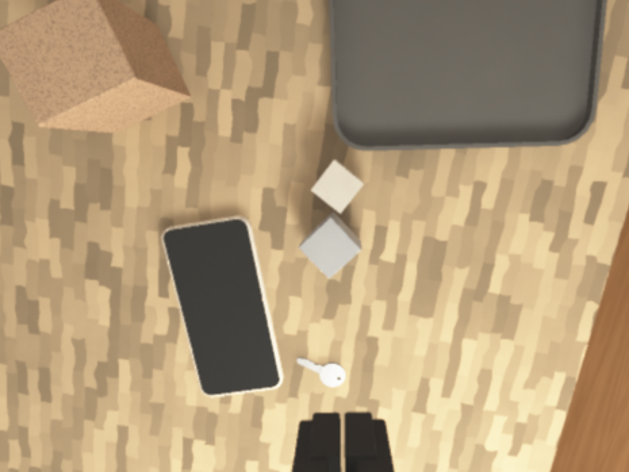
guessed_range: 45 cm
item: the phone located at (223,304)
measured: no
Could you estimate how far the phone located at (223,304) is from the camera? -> 40.6 cm.
